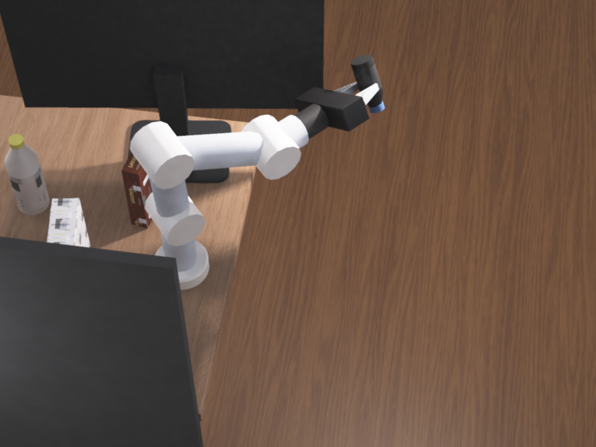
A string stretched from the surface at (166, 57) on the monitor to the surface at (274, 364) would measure 4 feet.
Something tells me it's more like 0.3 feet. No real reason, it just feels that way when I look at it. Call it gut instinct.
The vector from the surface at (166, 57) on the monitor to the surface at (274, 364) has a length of 4 feet.
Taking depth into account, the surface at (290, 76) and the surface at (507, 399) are 4.2 feet apart.
